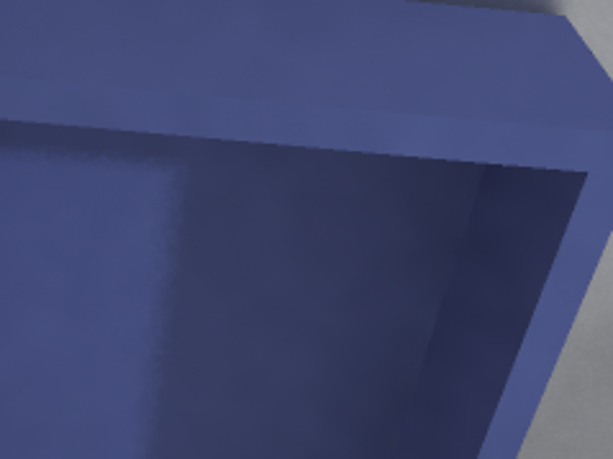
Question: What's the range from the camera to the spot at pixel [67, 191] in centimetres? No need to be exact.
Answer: 18 centimeters

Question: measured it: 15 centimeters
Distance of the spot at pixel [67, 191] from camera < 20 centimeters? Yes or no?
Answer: Yes

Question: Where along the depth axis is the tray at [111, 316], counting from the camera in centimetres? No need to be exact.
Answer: 16 centimeters

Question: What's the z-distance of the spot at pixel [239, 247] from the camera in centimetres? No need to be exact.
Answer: 16 centimeters

